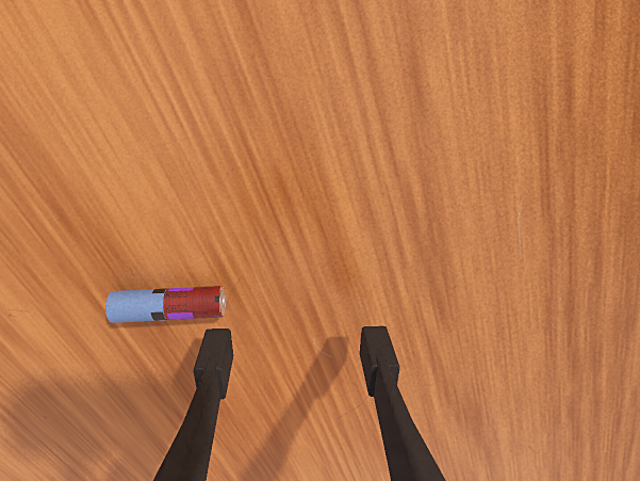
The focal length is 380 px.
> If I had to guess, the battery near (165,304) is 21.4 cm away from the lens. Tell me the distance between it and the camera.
Around 16.1 cm.
